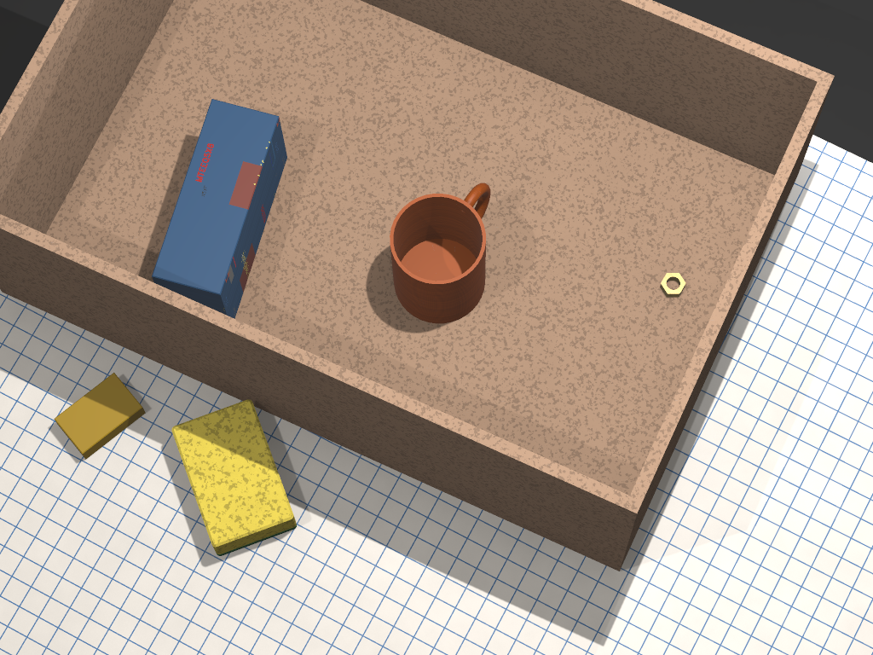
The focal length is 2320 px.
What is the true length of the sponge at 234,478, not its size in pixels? 0.4 ft
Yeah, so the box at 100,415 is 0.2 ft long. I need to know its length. 0.2 ft
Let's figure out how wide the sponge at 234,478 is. 0.2 ft
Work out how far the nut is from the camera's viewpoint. 6.3 ft
